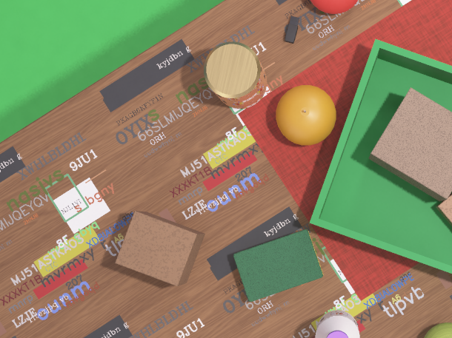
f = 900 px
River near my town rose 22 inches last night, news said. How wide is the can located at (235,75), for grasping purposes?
2.8 inches.
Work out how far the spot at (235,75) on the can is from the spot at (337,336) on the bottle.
14.1 inches.
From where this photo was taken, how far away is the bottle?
44.2 inches.
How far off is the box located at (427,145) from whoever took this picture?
46.5 inches.
